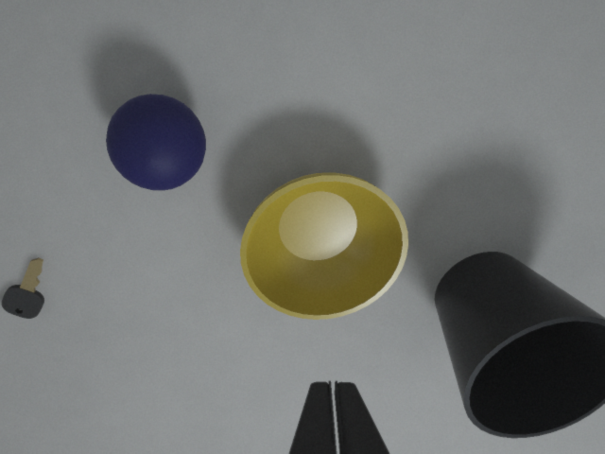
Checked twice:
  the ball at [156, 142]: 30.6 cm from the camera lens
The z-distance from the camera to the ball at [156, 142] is 30.6 cm.
